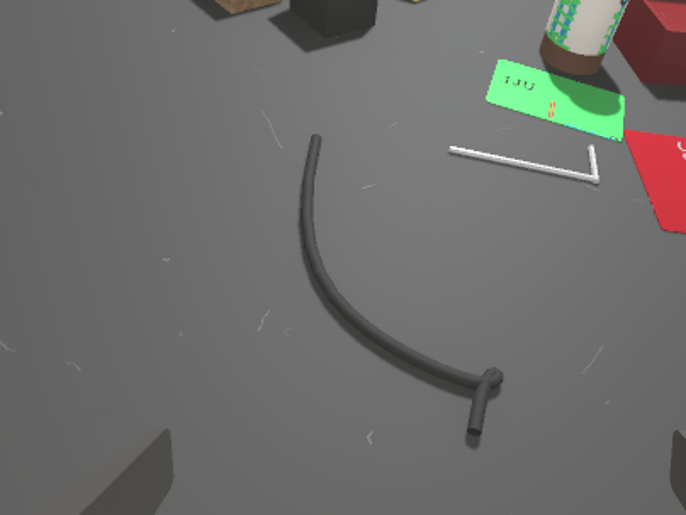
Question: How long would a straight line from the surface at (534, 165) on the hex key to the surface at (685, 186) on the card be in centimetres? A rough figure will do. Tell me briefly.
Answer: About 9 cm apart.

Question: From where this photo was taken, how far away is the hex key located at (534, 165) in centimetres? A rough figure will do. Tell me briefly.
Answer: Somewhere near 33 cm.

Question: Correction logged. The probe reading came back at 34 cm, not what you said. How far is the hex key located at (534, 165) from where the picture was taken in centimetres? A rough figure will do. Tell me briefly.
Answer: According to the information above, 34 cm.

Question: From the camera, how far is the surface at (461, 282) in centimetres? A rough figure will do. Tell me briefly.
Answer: Depth: 28 cm.

